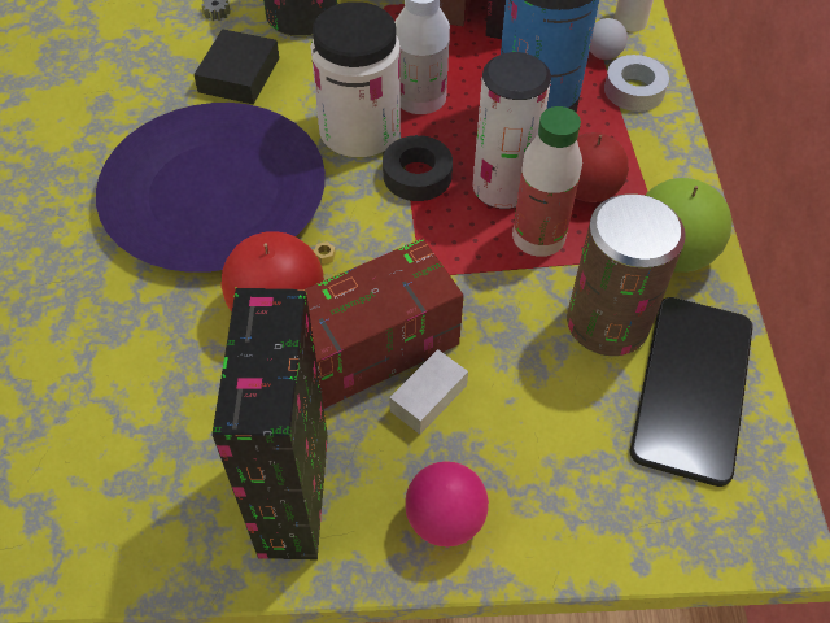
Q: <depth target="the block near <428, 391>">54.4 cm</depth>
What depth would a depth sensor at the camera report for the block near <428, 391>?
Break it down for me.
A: Depth ≈ 54.4 cm (from the question)
So the depth is 54.4 cm.
